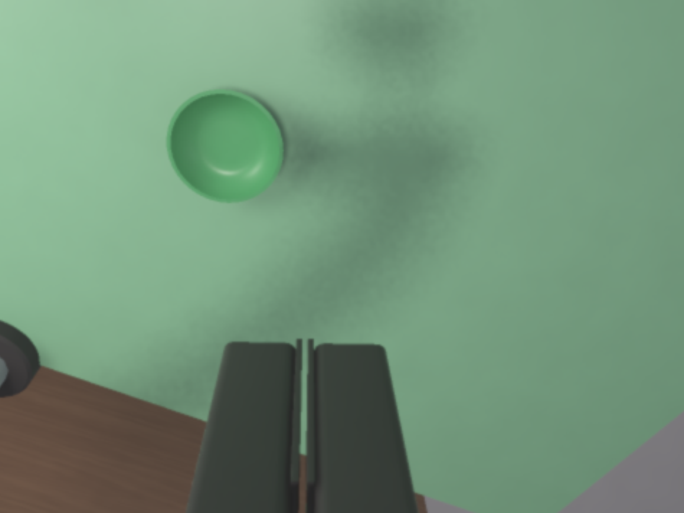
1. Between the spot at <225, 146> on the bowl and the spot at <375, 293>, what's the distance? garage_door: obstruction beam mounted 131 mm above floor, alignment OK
It's about 188 mm.
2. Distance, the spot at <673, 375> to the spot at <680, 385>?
They're about 18 mm apart.
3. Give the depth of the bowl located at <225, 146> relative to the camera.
Roughly 387 mm.
